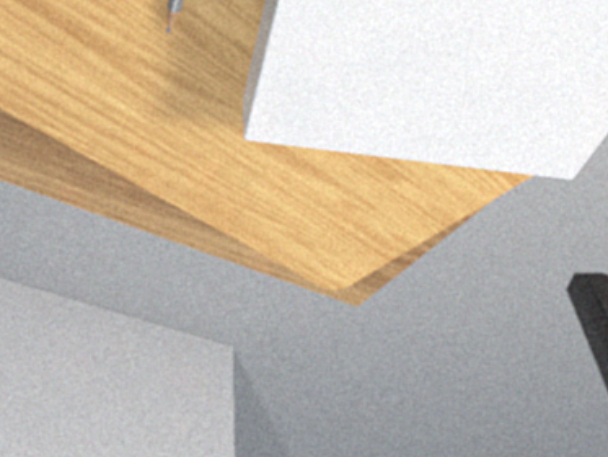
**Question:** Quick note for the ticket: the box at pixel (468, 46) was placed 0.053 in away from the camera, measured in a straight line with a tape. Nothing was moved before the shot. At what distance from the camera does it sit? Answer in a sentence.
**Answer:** About 13.3 in, going by the photo. Is 0.053 in a typo?

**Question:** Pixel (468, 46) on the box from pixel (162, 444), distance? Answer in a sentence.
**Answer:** They're about 62.6 in apart.

